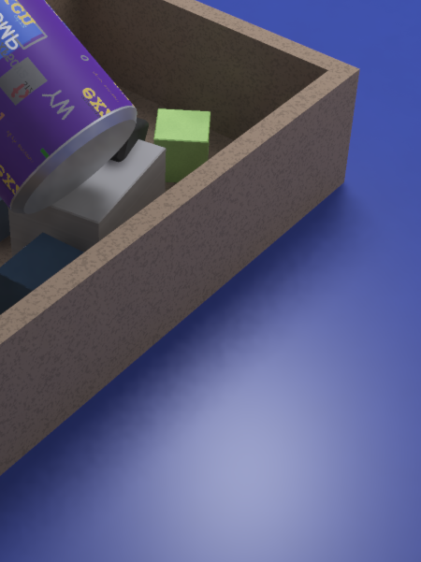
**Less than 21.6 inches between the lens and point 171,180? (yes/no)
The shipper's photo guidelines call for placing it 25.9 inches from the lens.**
no

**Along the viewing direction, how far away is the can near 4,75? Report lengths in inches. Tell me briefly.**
21.3 inches from the camera.

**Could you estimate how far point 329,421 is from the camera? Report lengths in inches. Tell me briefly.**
22.7 inches.

